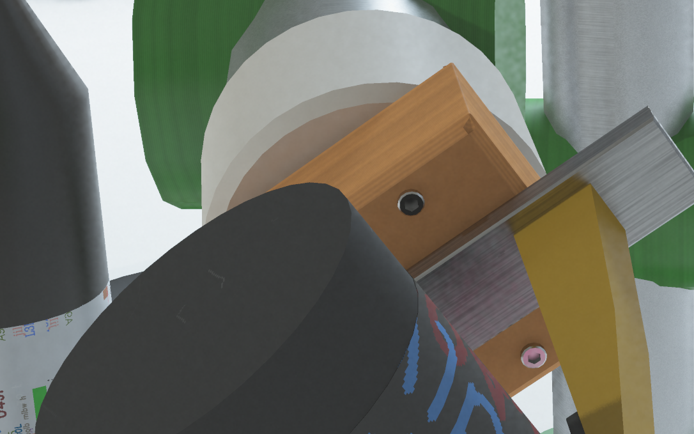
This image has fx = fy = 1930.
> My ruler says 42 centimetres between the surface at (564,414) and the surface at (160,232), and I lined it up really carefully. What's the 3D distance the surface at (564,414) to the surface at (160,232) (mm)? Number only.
420
